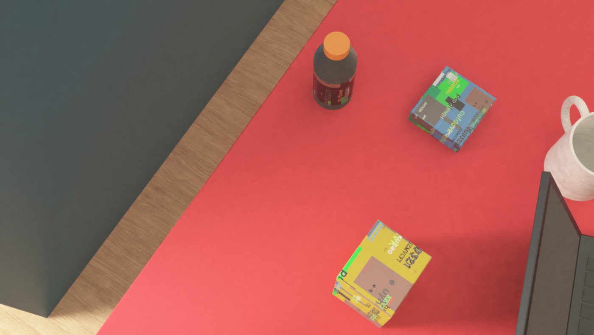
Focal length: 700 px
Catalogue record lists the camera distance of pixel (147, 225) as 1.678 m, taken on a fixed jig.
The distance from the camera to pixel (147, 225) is 1.678 m.
